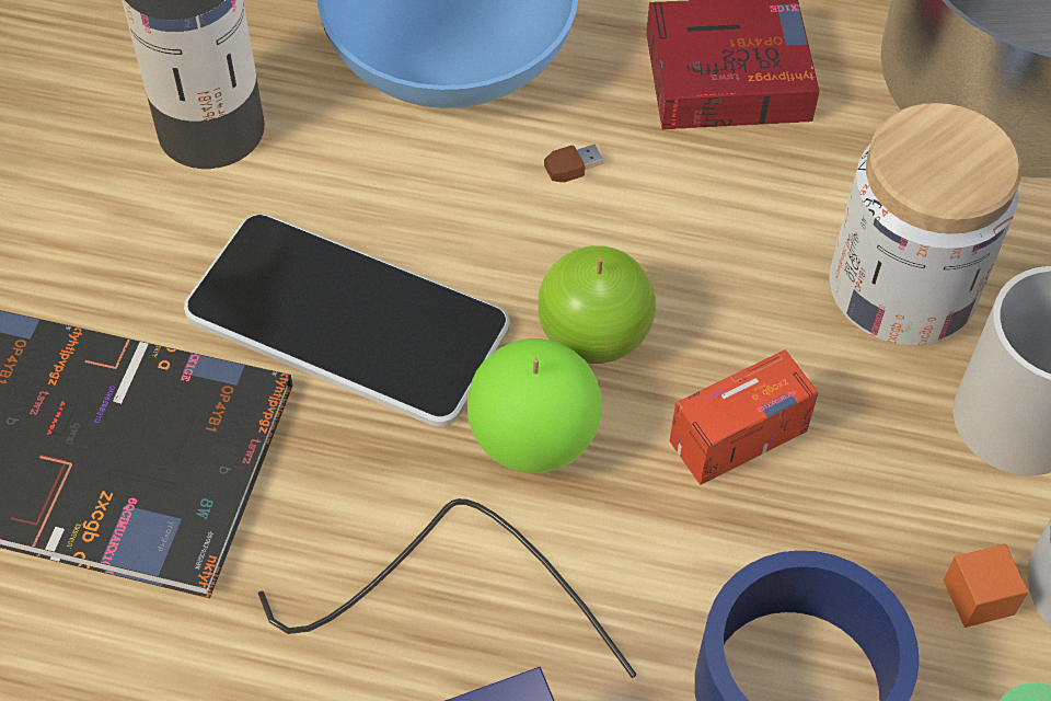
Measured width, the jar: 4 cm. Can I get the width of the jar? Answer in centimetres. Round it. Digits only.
4
